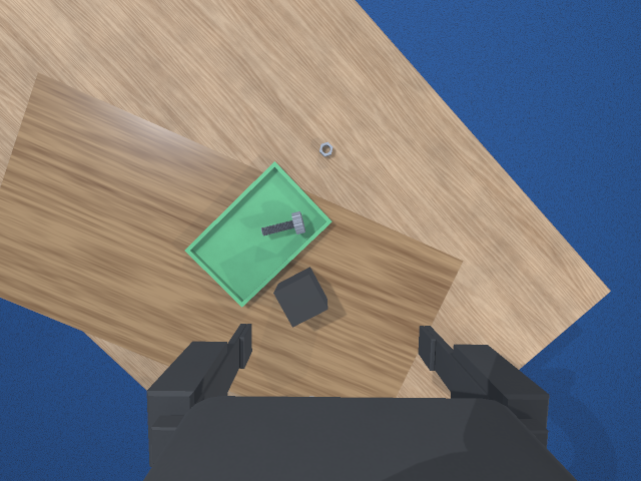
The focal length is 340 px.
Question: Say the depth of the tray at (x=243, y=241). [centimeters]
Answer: 45.8 centimetres

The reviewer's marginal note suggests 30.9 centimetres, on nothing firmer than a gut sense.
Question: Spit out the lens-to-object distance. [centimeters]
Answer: 45.8 centimetres

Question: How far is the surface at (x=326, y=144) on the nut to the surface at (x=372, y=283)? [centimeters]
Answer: 19.7 centimetres

